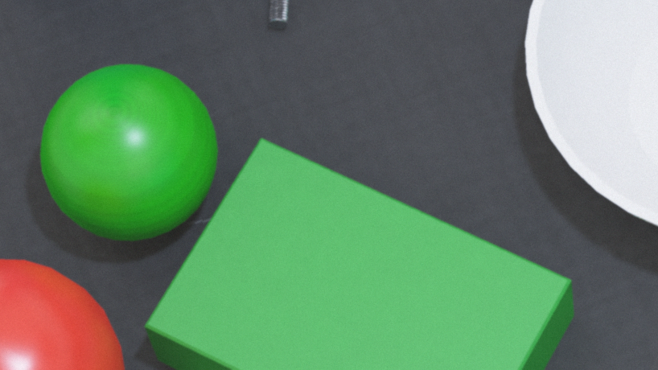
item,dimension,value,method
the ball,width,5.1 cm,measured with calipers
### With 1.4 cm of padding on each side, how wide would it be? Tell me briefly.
That would be 7.9 cm.

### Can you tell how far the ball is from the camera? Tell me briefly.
The distance from the camera to the ball is 82.1 cm.

